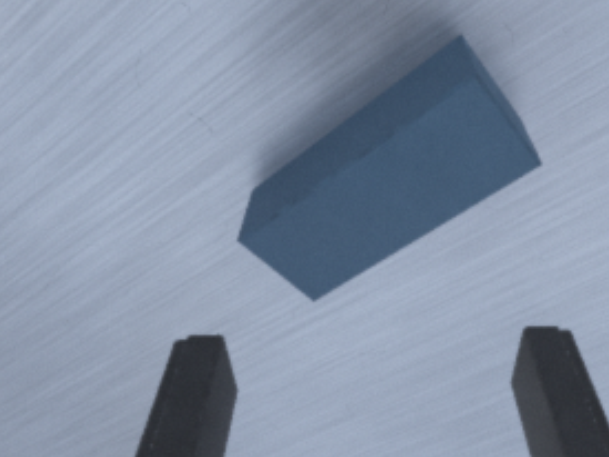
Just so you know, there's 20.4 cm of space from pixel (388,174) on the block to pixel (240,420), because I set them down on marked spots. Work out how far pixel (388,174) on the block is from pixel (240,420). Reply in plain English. Straight-line distance, pixel (388,174) on the block to pixel (240,420): 20.4 cm.
